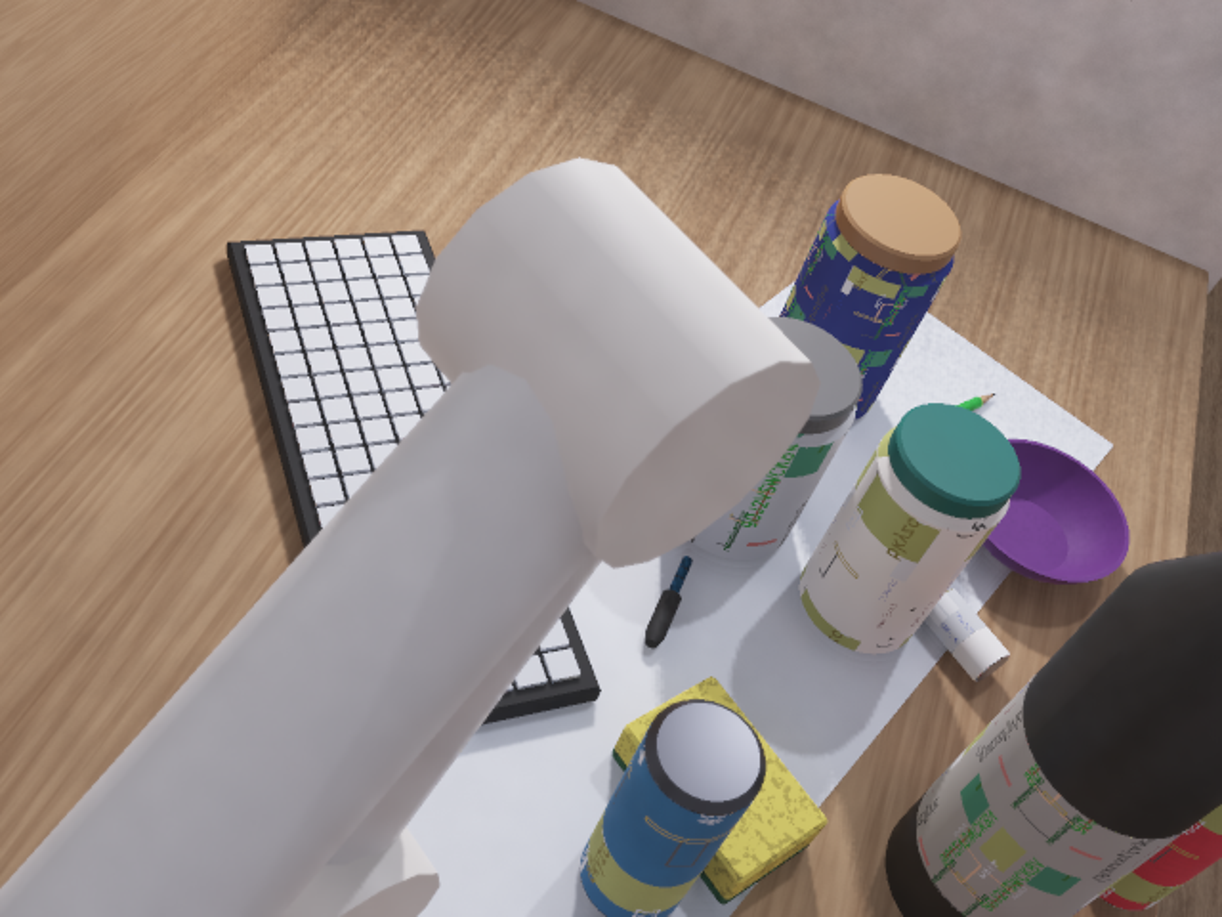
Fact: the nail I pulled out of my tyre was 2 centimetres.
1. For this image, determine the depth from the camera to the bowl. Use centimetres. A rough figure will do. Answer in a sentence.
I'd estimate 88 centimetres.
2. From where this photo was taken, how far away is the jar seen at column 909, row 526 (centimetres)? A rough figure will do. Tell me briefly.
Somewhere near 69 centimetres.
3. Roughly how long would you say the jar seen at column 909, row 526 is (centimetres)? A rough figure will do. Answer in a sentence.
That's around 15 centimetres.
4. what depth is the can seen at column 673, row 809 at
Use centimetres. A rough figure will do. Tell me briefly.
Roughly 55 centimetres.
